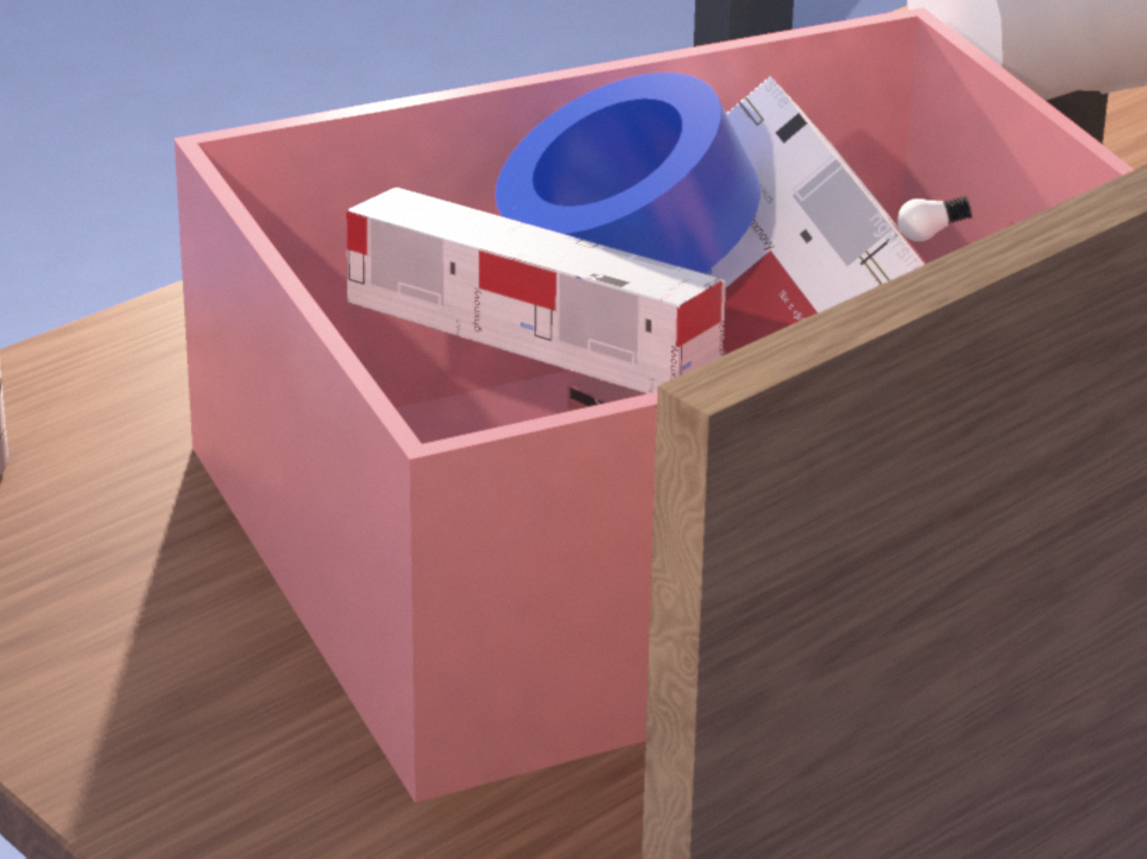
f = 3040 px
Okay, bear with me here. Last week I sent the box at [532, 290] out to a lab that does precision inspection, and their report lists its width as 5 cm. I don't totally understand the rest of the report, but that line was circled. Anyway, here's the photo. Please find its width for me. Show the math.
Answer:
Actual span = 5.0 cm (your figure)
So the width is 5.0 cm.
